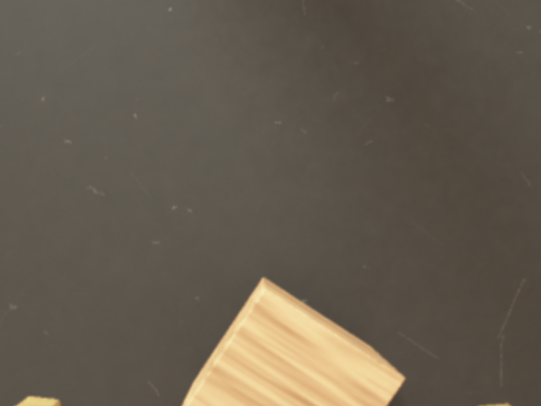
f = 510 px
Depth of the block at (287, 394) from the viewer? 4.8 inches
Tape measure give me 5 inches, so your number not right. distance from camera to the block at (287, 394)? 5 inches
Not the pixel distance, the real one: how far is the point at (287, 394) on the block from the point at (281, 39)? 4.8 inches
